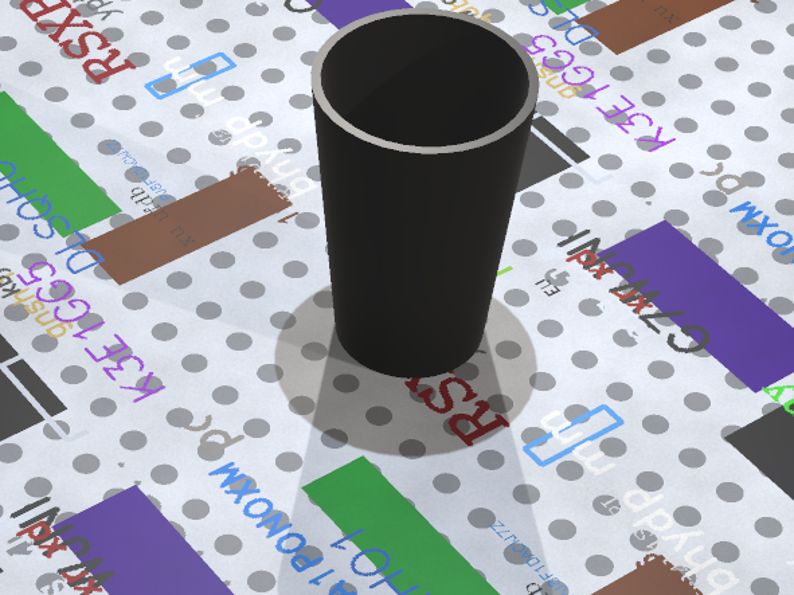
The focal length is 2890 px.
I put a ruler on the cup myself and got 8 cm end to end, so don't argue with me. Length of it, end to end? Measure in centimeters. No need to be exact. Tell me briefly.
The span of the cup along its longest direction is 8 cm.

